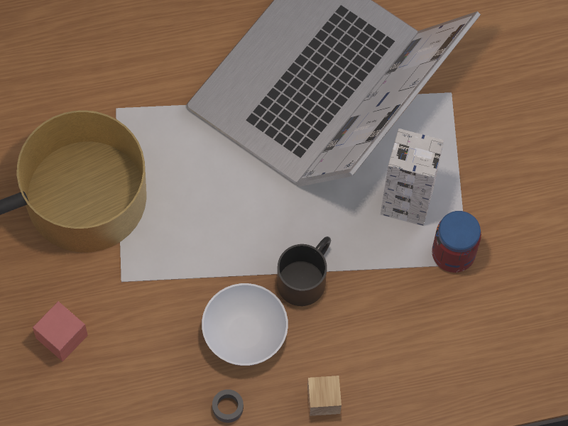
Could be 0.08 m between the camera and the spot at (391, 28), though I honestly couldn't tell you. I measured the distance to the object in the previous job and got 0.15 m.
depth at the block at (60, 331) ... 3.17 m.
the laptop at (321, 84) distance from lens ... 3.37 m.
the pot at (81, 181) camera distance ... 3.31 m.
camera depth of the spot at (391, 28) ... 3.41 m.
